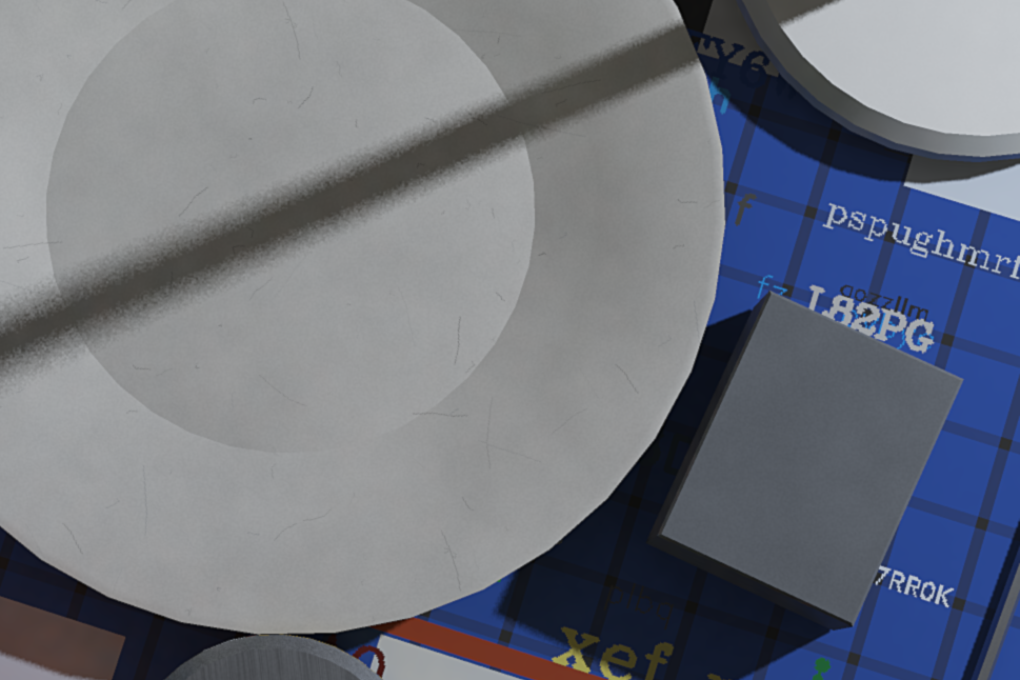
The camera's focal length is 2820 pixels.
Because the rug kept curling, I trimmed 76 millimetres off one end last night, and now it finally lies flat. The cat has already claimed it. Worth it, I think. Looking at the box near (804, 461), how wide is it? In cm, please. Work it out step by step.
Distance from the camera ≈ 77.3 cm
Edges: (703, 415), (905, 508)
Apparent size = √((905 − 703)² + (508 − 415)²) = 222 px
True size = distance from the camera × apparent size / focal length = 77.3 × 222 / 2820 = 6.1 cm
